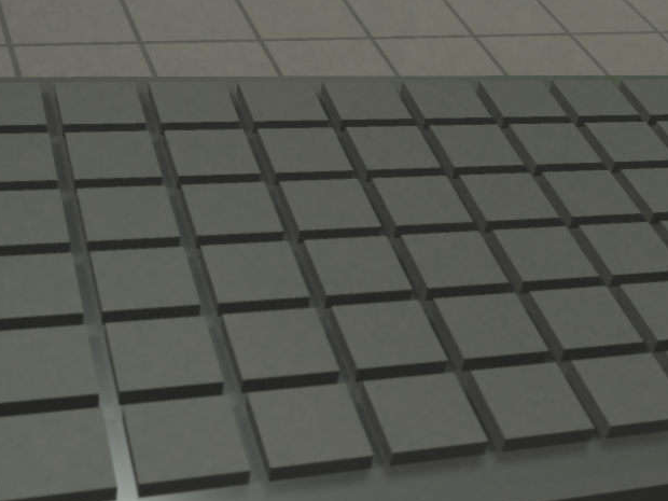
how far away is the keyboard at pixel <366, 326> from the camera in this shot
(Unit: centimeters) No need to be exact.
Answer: 21 cm
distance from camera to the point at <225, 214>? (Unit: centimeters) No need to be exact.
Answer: 23 cm
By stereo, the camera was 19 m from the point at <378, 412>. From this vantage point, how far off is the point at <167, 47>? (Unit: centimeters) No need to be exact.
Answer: 31 cm
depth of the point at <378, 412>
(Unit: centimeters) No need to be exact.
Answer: It looks closer to 19 cm, so I'd double-check that 19 m.
